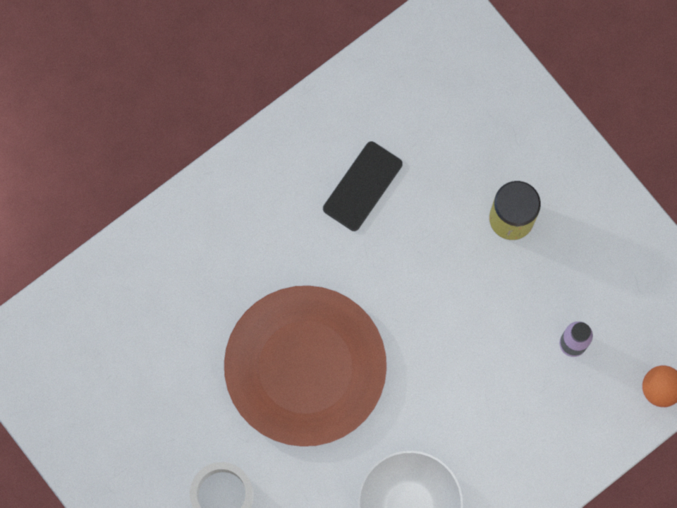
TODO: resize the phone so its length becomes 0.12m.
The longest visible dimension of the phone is 0.14m.
